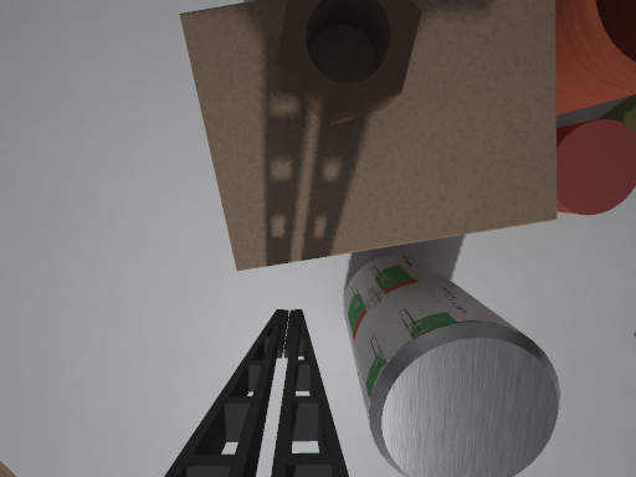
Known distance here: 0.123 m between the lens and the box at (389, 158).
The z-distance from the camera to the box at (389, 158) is 0.123 m.
